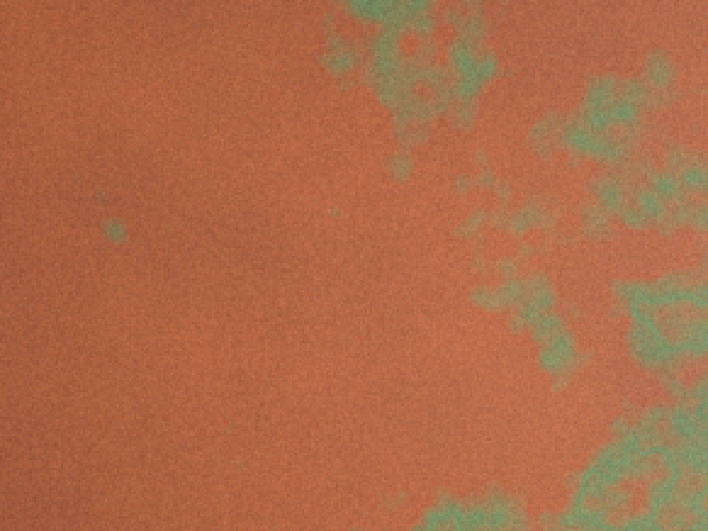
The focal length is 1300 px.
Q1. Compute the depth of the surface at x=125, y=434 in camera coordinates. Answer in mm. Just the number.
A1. 167

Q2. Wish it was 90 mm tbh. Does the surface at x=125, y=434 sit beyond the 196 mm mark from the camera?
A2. nope

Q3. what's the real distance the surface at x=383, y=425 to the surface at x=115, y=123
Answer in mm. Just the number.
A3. 51

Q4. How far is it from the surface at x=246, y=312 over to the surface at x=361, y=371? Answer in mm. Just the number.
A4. 16

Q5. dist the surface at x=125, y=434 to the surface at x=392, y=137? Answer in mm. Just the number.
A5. 52

